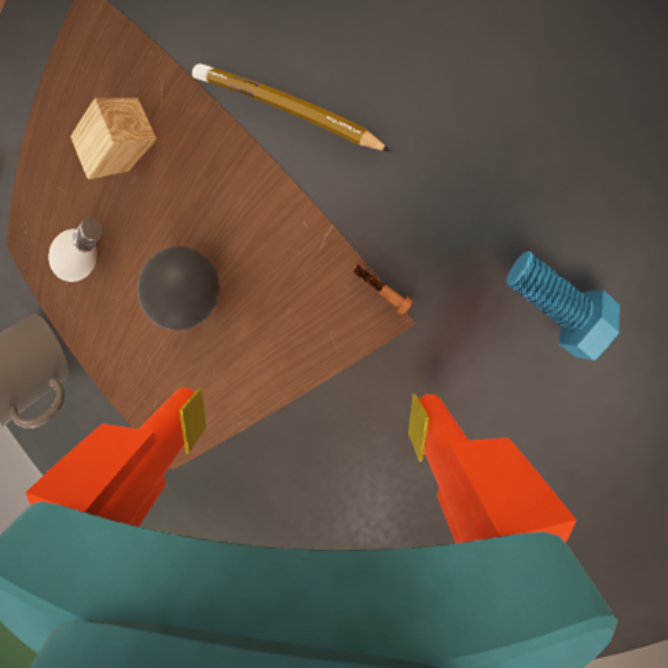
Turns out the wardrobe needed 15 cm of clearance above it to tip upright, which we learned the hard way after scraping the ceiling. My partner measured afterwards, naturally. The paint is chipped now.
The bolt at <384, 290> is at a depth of 14.7 cm.
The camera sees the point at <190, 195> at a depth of 16.4 cm.
